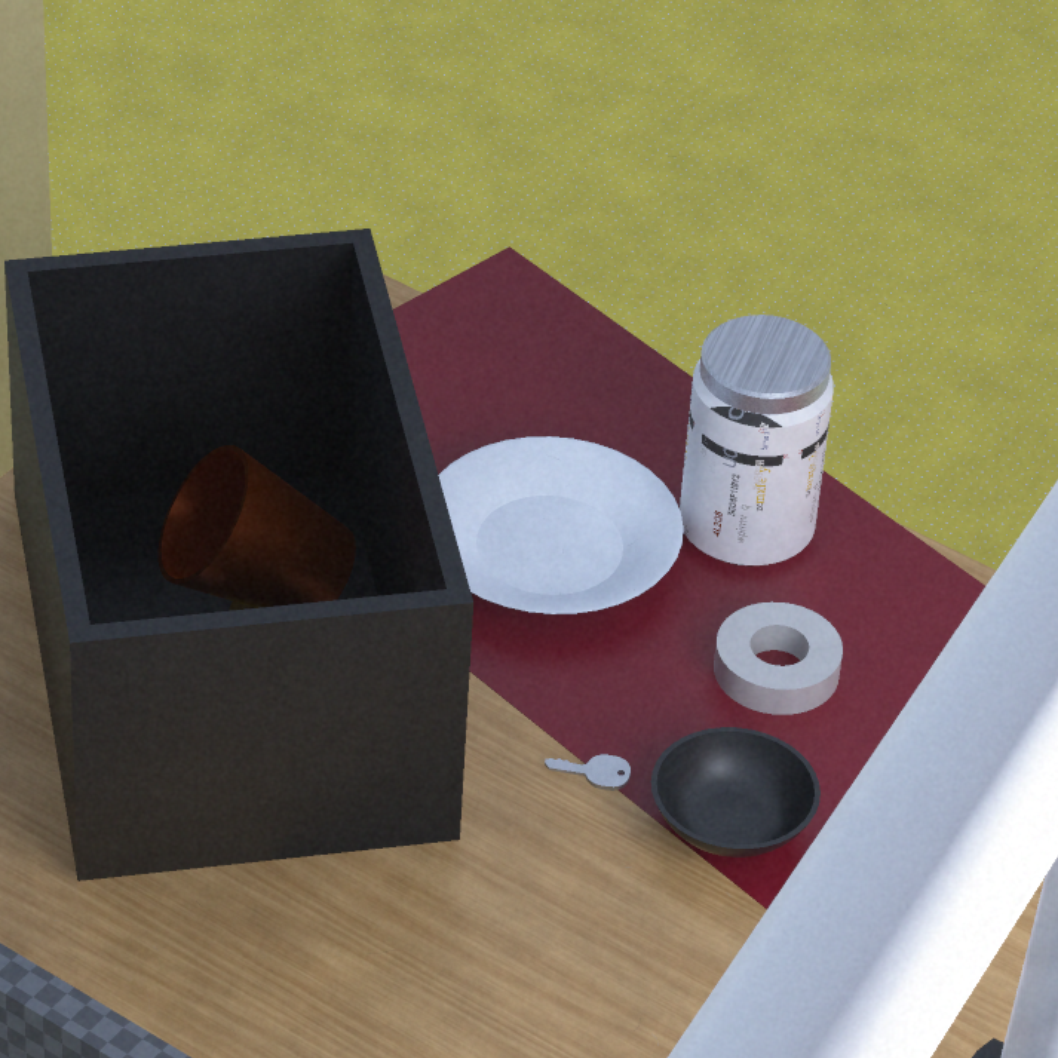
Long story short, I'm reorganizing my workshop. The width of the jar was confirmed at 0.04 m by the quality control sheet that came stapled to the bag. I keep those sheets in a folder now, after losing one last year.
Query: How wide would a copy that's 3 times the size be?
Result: That comes to 0.12 m.
